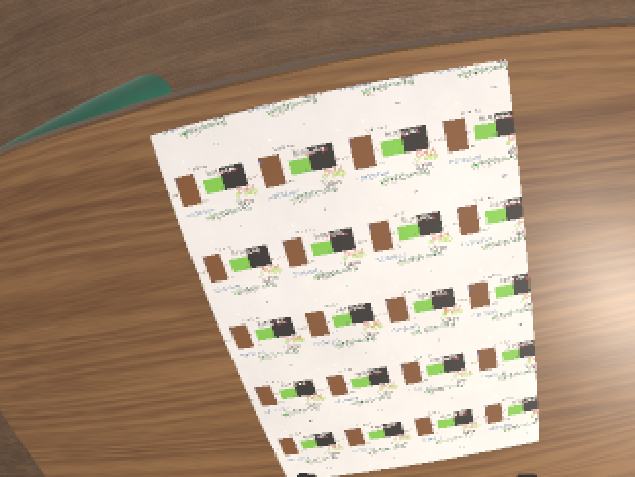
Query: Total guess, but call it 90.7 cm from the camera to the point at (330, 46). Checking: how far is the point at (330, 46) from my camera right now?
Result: 90.3 cm
